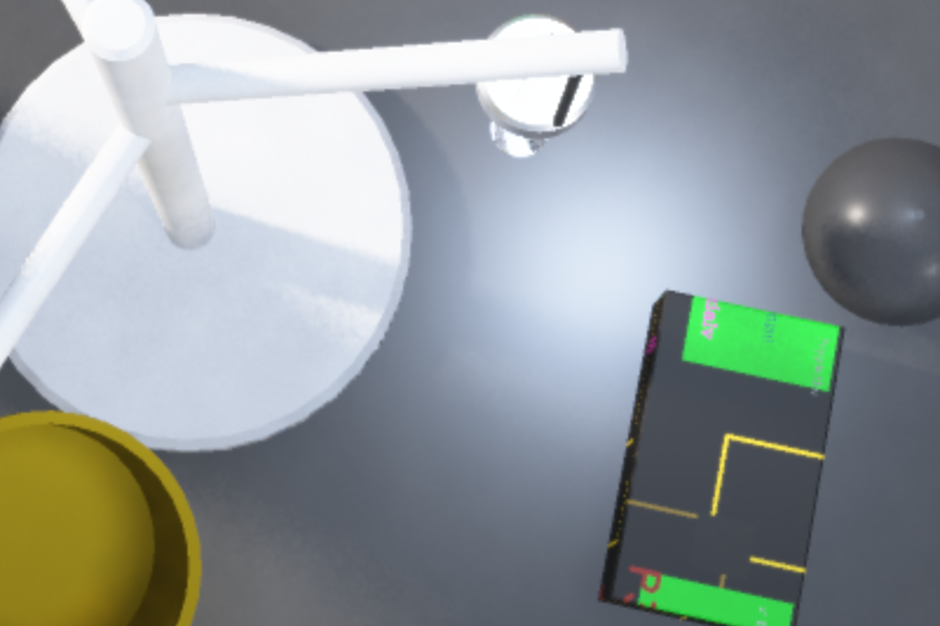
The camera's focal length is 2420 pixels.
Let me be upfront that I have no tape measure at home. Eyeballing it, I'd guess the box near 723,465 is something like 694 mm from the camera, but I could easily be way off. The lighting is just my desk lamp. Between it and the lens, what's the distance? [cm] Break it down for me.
Physical span ≈ 5.7 cm
Edges: (626, 447), (819, 483)
Apparent span = √((819 − 626)² + (483 − 447)²) = 196 px
Distance from the camera = focal length × physical span / apparent span = 2420 × 5.7 / 196 = 70.4 cm
